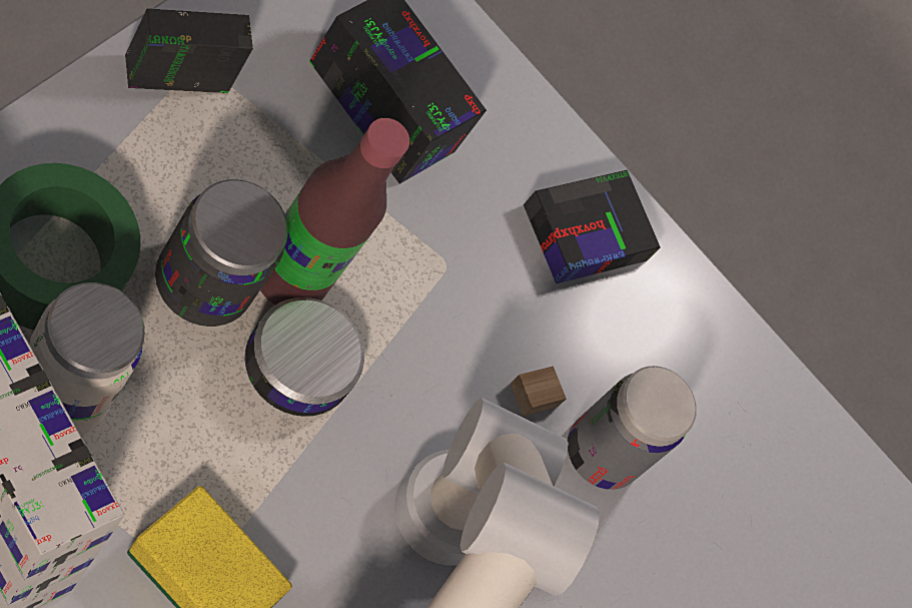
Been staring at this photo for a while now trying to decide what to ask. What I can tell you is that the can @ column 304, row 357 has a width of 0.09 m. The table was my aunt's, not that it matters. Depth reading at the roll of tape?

It's 1.92 m away.

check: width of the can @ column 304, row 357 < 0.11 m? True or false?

True.

